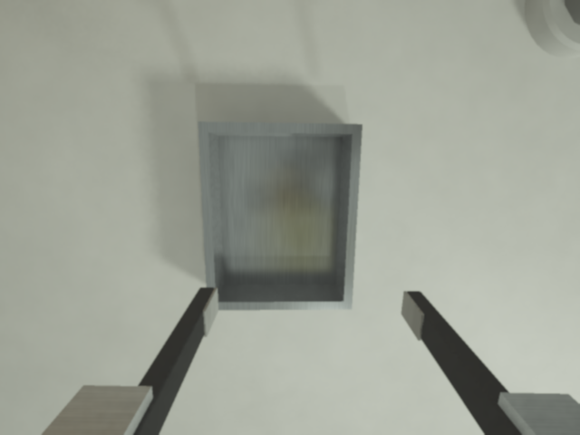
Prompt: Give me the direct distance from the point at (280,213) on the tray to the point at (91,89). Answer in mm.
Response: 190

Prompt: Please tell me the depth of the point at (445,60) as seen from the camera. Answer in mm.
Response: 253

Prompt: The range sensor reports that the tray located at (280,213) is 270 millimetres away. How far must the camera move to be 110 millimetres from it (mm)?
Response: 160

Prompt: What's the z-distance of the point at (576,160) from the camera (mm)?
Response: 273

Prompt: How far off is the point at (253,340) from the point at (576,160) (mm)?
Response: 349

